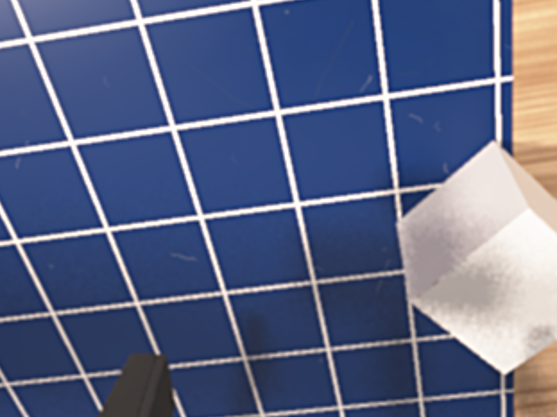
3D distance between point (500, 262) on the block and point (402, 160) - 4.7 centimetres
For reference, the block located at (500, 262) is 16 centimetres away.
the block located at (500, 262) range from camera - 16 centimetres
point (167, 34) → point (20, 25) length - 4.1 centimetres
